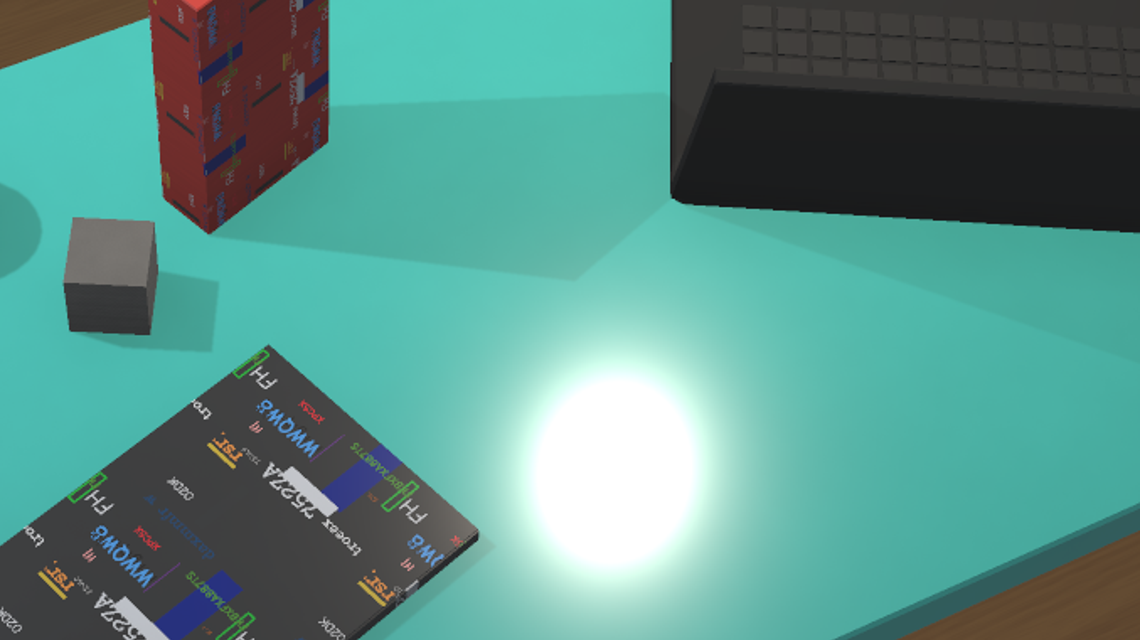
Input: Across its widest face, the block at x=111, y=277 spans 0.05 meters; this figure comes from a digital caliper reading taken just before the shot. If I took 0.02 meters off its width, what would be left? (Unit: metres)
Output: Going by the figure you gave, it's 0.03 meters.
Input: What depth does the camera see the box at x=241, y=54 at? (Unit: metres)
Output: 1.45 meters from the camera.
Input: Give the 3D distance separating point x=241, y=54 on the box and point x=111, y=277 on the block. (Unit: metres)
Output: It comes to 0.14 meters.
